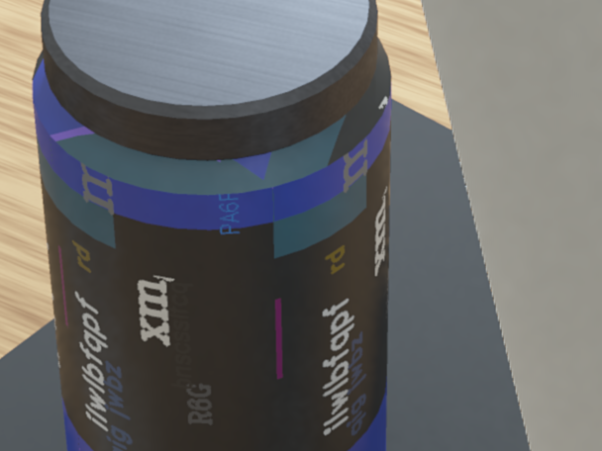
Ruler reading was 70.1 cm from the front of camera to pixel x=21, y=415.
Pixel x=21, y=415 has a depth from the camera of 70.1 cm.
